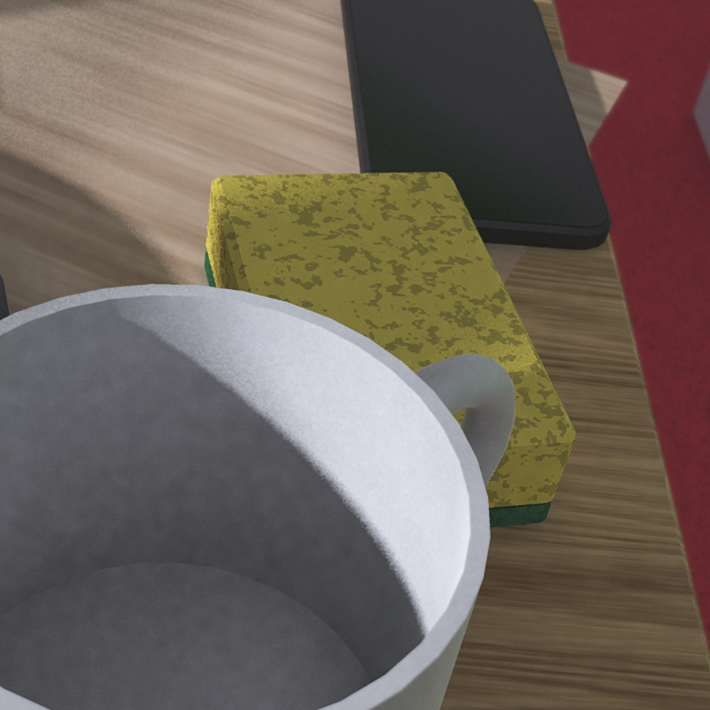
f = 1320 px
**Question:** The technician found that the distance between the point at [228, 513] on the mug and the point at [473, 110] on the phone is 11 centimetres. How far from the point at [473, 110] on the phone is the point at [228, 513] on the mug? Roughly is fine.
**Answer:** It comes to 11 centimetres.

